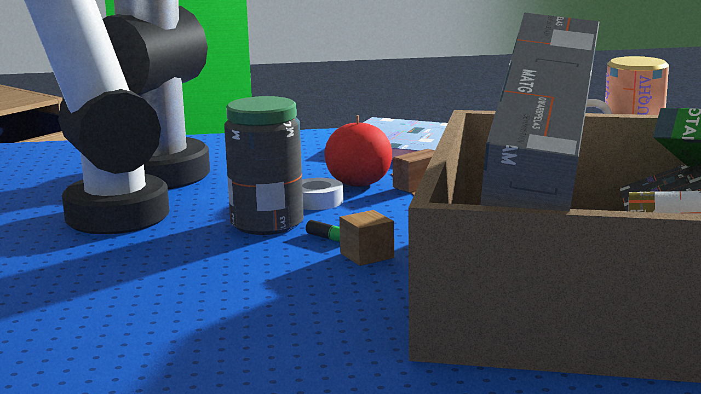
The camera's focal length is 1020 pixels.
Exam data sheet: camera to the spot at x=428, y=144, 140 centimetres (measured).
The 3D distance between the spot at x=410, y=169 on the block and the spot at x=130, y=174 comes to 34 centimetres.
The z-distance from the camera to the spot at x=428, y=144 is 140 centimetres.
